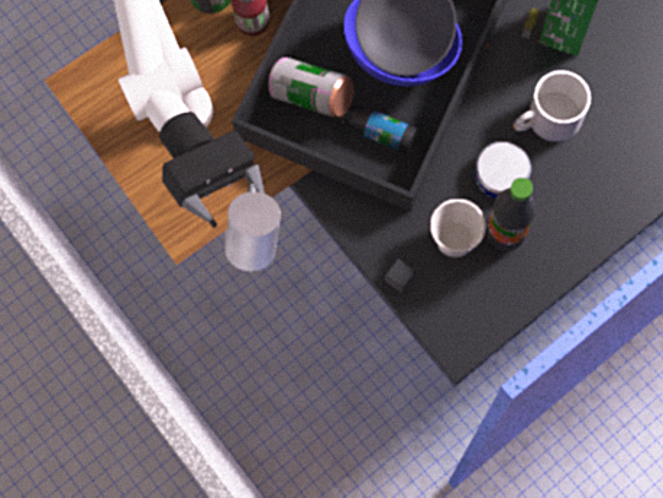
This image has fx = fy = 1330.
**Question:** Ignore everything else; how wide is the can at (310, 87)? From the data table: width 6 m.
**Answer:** About 6 centimeters, going by the photo. Is 6 m a typo?

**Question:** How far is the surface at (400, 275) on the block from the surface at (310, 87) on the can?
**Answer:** That's roughly 32 centimeters.

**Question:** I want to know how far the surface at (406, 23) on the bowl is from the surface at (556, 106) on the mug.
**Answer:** Looks like 27 centimeters.

